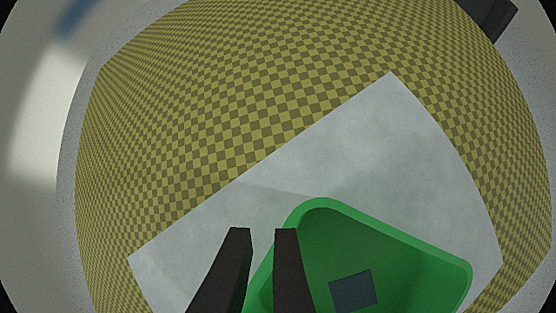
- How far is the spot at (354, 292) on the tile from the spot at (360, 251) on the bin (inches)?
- around 1.9 inches
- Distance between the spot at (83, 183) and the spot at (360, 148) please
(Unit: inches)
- around 25.2 inches
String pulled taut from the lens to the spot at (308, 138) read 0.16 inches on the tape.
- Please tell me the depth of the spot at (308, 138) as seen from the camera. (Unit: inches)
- It looks closer to 8.3 inches, so I'd double-check that 0.16 inches.
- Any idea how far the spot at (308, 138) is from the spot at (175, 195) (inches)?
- around 7.7 inches
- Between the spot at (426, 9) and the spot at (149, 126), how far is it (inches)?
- around 23.7 inches
